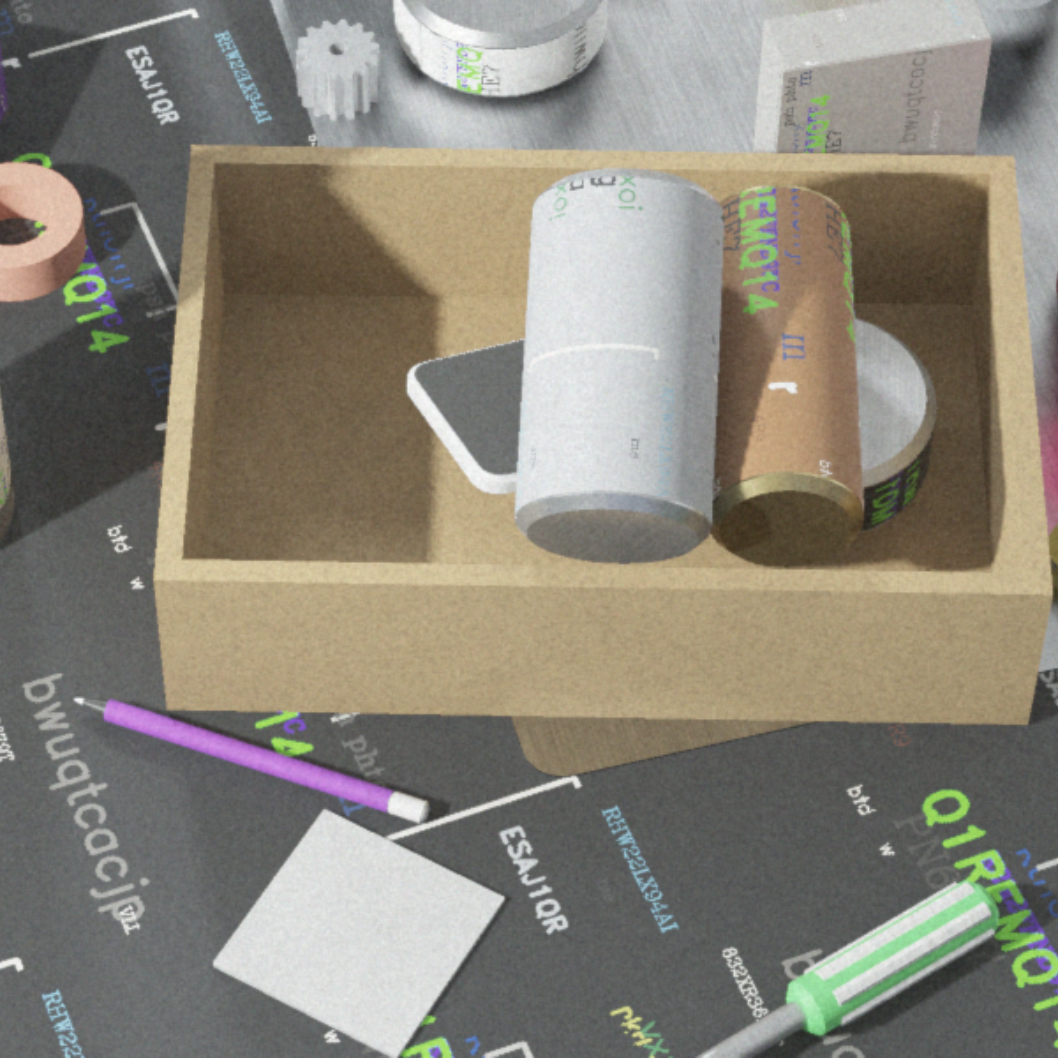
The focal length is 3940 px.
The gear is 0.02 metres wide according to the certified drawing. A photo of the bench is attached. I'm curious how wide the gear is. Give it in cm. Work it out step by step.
Real size: about 2.0 cm (given)
No estimate is needed, so the answer is 2.0 cm.
